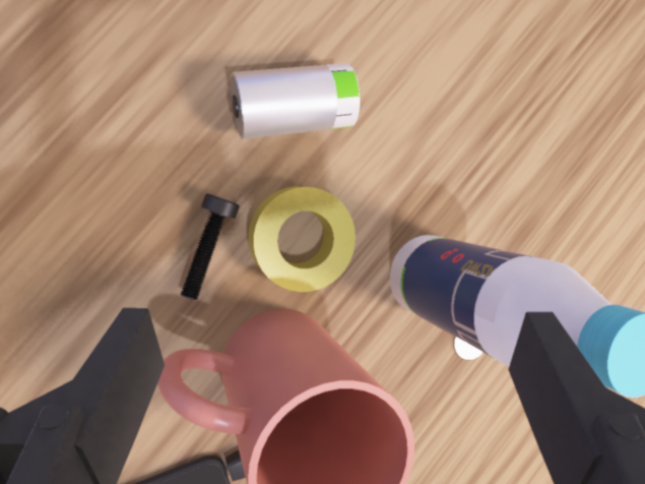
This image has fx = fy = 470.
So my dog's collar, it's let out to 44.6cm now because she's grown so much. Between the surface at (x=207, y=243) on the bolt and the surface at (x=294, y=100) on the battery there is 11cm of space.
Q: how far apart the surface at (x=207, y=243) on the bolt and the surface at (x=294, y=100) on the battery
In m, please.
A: 0.11 meters
